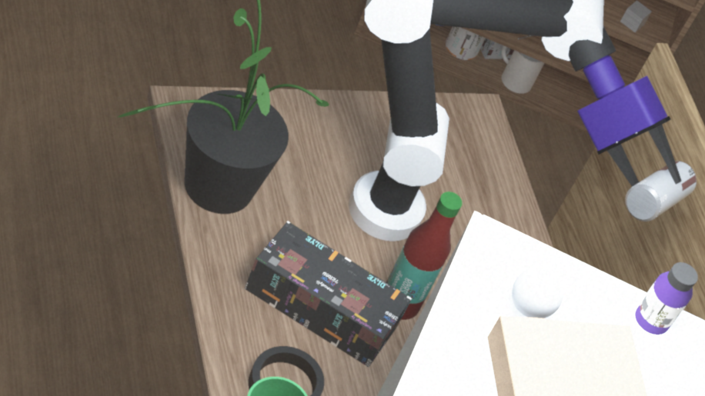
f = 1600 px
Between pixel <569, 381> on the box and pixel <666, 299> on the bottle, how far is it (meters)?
0.16 meters.

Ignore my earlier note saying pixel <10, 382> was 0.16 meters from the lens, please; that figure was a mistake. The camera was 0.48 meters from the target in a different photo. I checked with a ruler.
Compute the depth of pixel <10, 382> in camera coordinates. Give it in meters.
3.01 meters.

